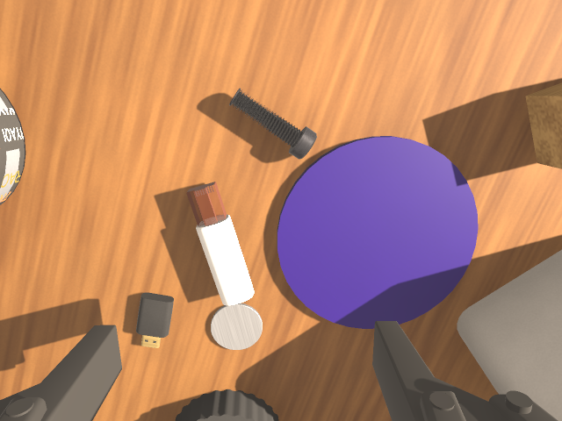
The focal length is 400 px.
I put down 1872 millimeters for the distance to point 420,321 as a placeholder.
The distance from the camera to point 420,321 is 194 millimeters.
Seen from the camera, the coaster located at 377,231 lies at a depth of 176 millimeters.
